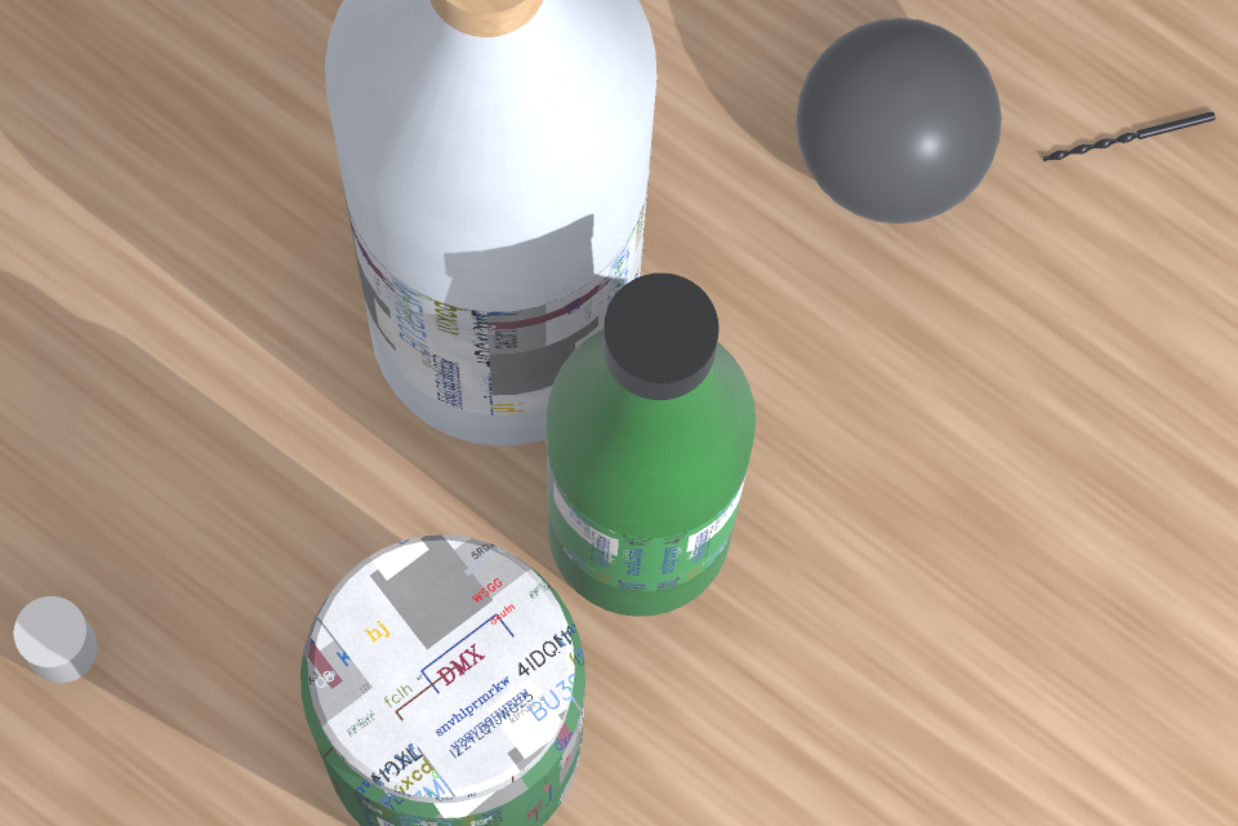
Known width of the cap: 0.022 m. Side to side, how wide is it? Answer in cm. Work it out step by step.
True size ≈ 2.2 cm (from the question)
Answer: 2.2 cm
